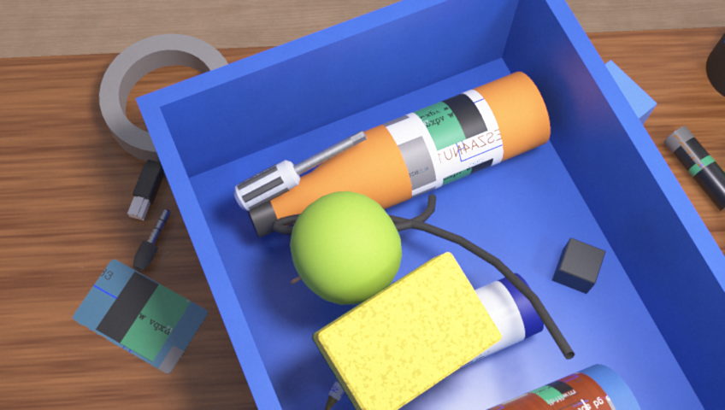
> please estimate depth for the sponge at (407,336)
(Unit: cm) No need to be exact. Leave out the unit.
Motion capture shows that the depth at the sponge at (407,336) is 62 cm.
62
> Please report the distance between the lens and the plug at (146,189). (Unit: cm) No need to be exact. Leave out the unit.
79
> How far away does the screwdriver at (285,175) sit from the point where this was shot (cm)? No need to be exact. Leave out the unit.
72
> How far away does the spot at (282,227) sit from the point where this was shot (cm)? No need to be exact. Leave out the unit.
73
